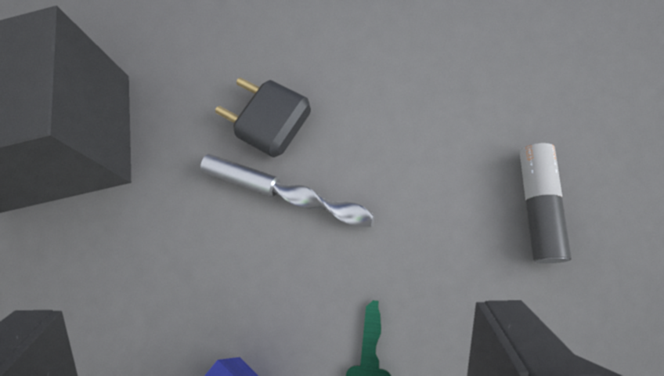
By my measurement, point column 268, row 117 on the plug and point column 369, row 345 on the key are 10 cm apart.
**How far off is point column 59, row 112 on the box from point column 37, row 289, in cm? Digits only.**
8.2

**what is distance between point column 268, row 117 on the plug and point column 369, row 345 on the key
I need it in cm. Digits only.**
10

